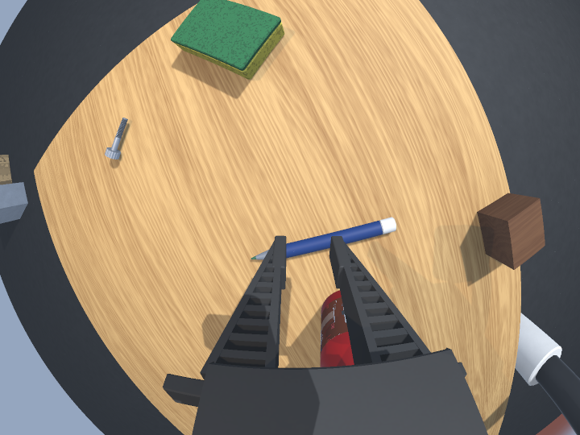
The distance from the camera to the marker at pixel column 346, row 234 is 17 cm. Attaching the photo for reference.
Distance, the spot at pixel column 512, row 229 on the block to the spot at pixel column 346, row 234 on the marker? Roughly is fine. Around 13 cm.
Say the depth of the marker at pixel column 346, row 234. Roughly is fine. 17 cm.
